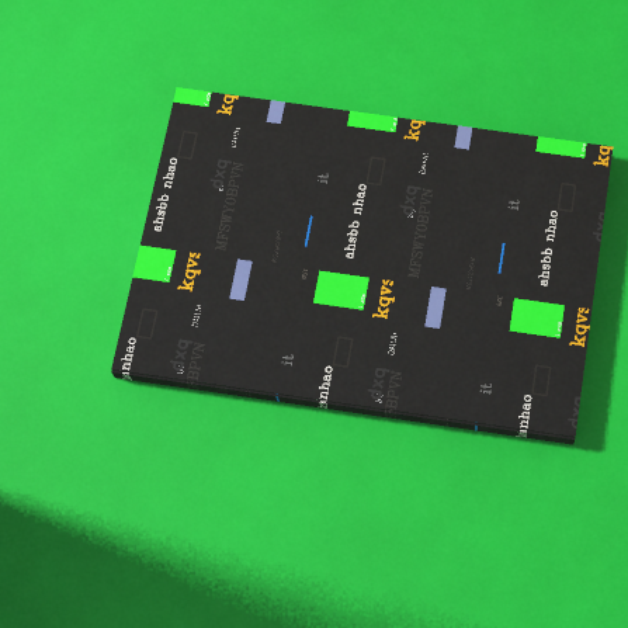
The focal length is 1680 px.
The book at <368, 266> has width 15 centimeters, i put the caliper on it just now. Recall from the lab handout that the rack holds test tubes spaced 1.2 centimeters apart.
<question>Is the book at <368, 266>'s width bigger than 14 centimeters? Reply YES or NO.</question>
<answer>YES</answer>
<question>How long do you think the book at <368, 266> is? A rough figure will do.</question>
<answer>roughly 22 centimeters</answer>
